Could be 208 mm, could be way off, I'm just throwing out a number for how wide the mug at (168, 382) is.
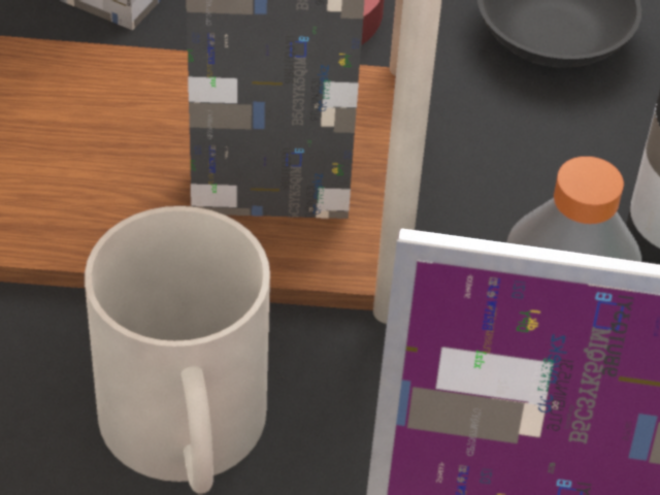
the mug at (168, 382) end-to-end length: 137 mm
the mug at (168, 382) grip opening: 83 mm
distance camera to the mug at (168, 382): 812 mm
